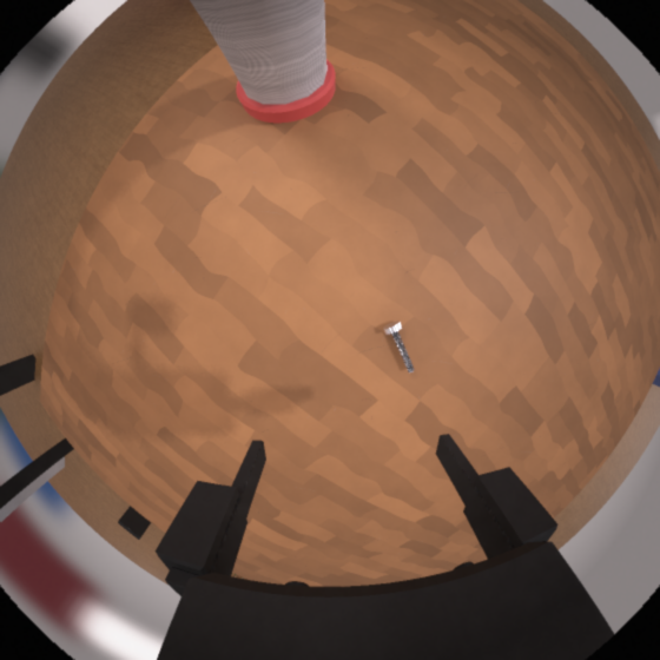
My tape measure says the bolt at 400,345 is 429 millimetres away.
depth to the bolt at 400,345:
429 millimetres
